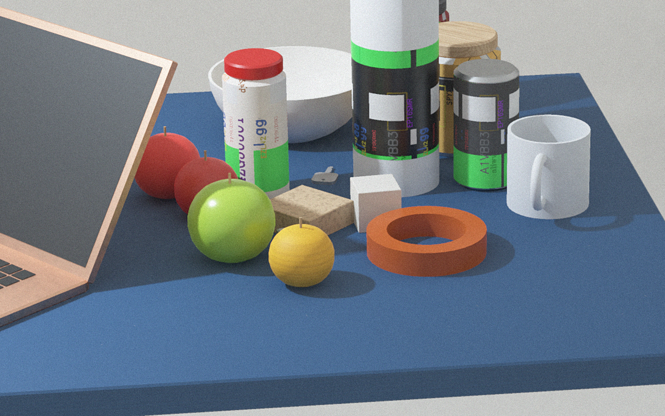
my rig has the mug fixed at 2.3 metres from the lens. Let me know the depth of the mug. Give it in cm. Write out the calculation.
Distance ≈ 230.0 cm (given)
So the depth is 230.0 cm.
